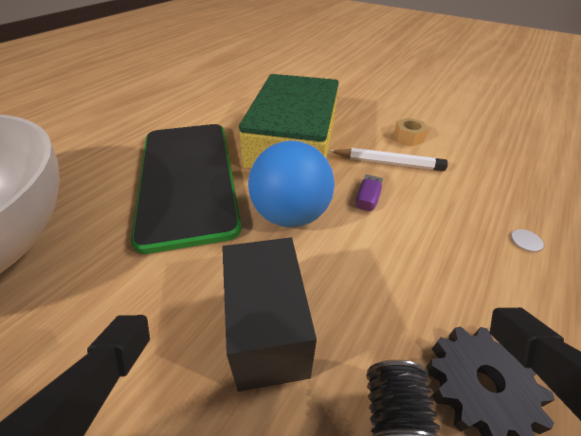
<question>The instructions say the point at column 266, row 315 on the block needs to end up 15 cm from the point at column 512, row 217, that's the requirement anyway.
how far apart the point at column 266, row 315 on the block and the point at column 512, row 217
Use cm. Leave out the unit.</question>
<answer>20.3</answer>
